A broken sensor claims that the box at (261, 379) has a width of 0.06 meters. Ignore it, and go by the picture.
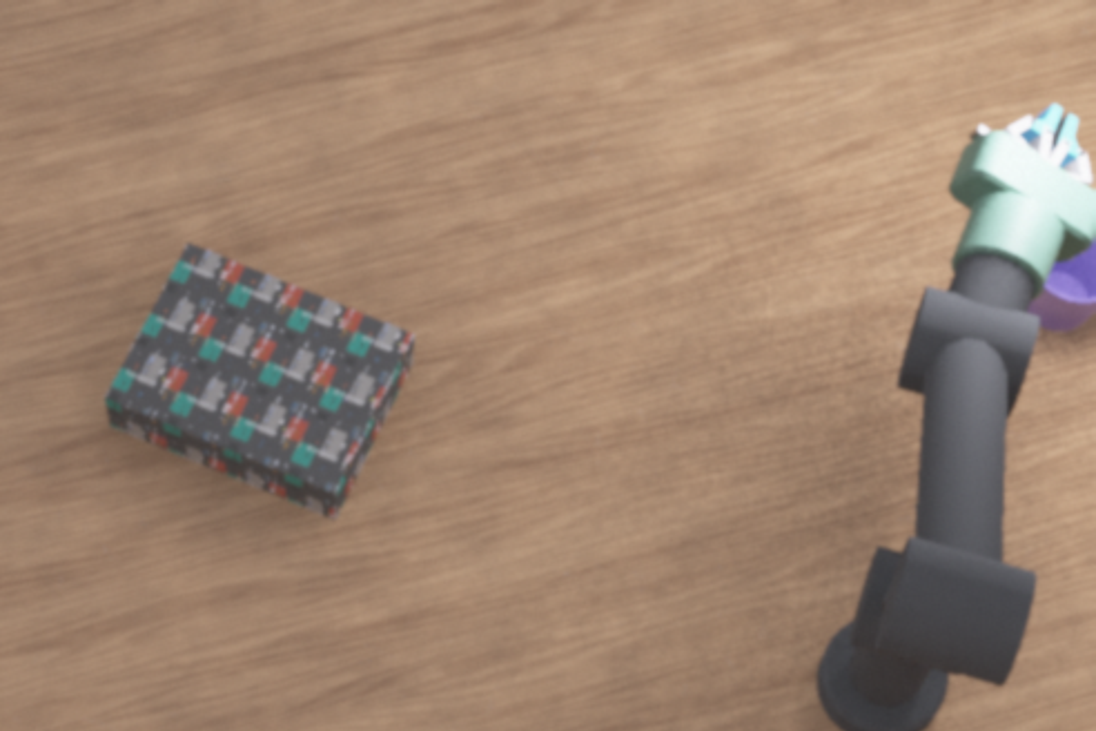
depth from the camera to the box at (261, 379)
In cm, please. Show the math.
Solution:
Real size: about 21.9 cm
Edges: (140, 329), (379, 429)
Size in pixels = sqrt((379 - 140)^2 + (429 - 329)^2) = 259 px
Focal length: about 2800 px
Distance from the camera = focal length * real size / size in pixels = 2800 * 21.9 / 259 = 236.8 cm
